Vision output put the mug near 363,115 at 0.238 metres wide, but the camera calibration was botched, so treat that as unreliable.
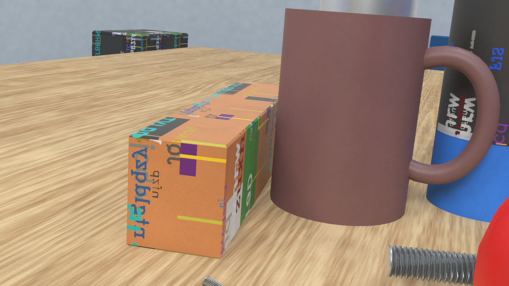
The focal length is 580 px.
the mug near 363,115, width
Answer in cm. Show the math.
Depth: about 27.9 cm
Endpoints: (276, 113), (496, 131)
Apparent size = sqrt((496 - 276)^2 + (131 - 113)^2) = 221 px
Physical size = depth * apparent size / focal length = 27.9 * 221 / 580 = 10.6 cm
